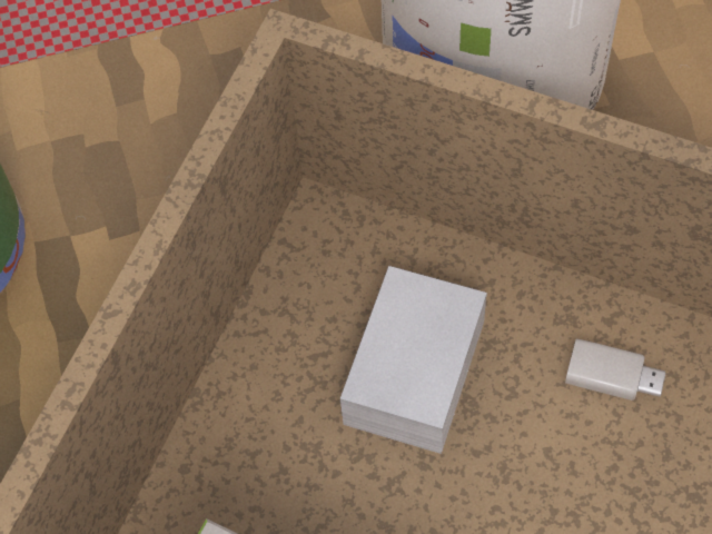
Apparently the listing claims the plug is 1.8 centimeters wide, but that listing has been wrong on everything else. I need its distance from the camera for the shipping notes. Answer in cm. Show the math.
Actual size ≈ 1.4 cm
Endpoints: (611, 394), (622, 349)
Apparent size = √((622 - 611)² + (394 - 349)²) = 46 px
Focal length ≈ 1410 px
Depth = focal length × actual size / apparent size = 1410 × 1.4 / 46 = 42.9 cm
